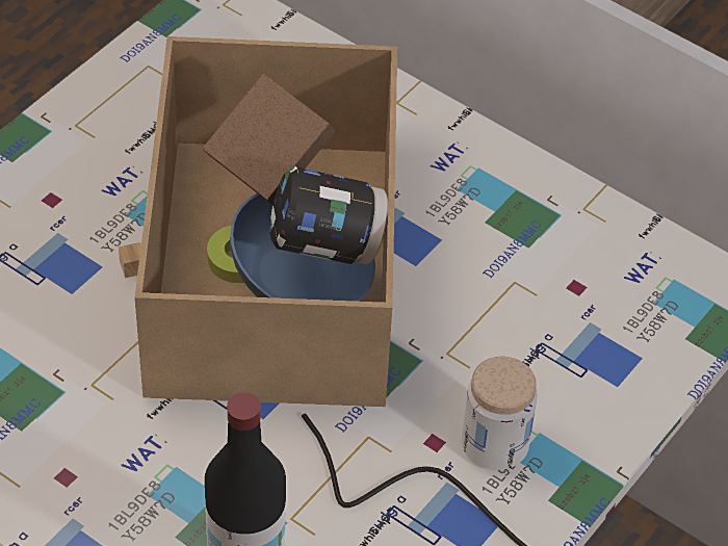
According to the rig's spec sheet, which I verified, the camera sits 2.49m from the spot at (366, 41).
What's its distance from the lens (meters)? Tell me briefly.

Depth: 2.49m.

